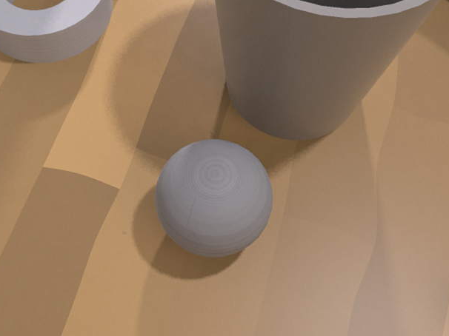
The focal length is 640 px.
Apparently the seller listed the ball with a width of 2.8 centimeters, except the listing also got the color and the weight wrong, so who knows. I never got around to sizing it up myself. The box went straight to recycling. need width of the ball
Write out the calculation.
Depth ~ 20.7 cm
Opposite edges: (158, 216), (269, 179)
Span in the image = sqrt((269 - 158)**2 + (216 - 179)**2) = 117 px
Real span = depth * span in the image / focal length = 20.7 * 117 / 640 = 3.8 cm
